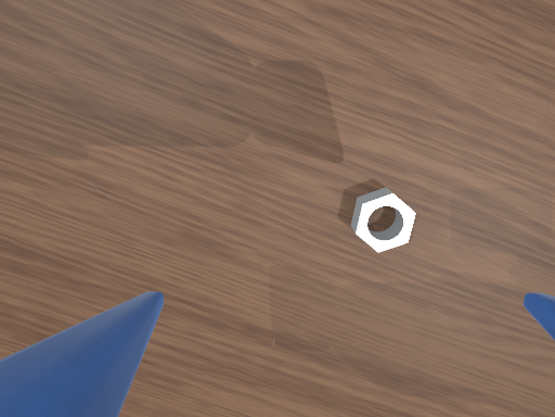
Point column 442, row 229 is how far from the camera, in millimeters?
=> 221
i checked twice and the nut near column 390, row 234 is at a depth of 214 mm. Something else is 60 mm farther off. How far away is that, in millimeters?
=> 274
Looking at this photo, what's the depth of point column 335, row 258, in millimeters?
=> 225
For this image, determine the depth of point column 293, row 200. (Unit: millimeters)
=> 217
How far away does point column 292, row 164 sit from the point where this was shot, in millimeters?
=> 213
